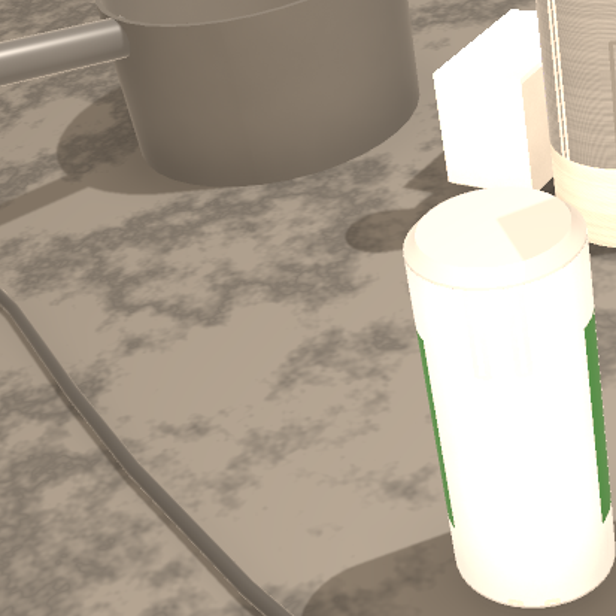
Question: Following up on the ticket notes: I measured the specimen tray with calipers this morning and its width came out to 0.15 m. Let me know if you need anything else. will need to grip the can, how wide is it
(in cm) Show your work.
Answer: Depth: about 42.7 cm
Edges: (430, 407), (599, 388)
Apparent size = sqrt((599 - 430)^2 + (407 - 388)^2) = 170 px
Focal length: about 1400 px
Physical size = depth * apparent size / focal length = 42.7 * 170 / 1400 = 5.2 cm
